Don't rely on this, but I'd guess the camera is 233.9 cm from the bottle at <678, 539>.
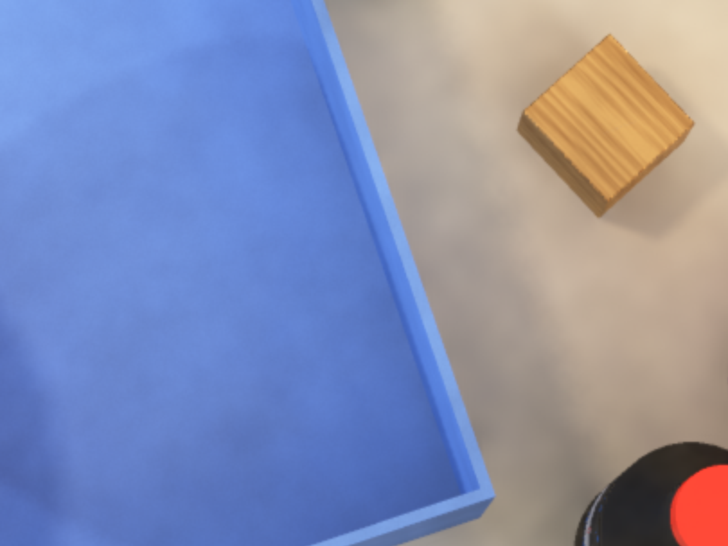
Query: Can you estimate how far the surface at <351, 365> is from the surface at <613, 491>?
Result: 17.1 cm
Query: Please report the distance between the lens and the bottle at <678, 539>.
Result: 111 cm
